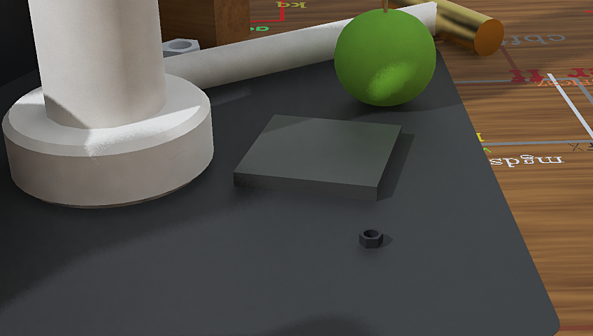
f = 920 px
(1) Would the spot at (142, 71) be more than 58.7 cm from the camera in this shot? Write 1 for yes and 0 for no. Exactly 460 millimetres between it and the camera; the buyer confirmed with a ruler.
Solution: 0.
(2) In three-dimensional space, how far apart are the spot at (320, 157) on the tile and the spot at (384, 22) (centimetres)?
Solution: Approximately 10.1 cm.
